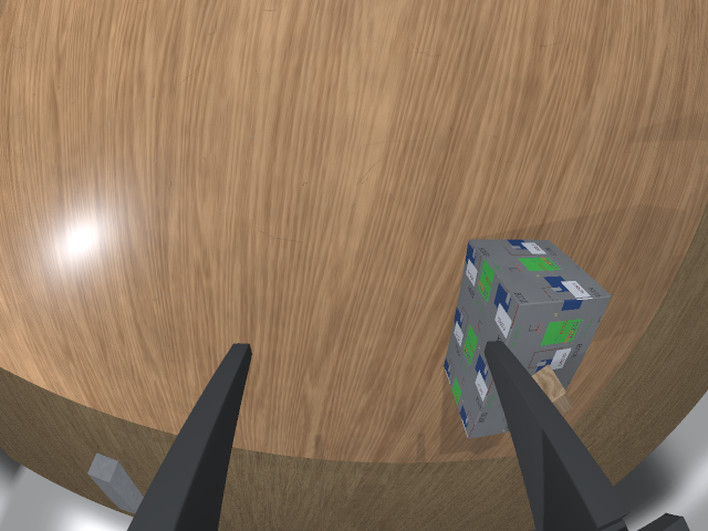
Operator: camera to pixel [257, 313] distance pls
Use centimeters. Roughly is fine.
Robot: About 31 centimetres
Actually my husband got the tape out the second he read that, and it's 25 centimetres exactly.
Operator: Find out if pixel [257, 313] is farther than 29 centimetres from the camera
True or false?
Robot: False
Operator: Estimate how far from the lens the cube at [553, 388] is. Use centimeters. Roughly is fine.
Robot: About 17 centimetres
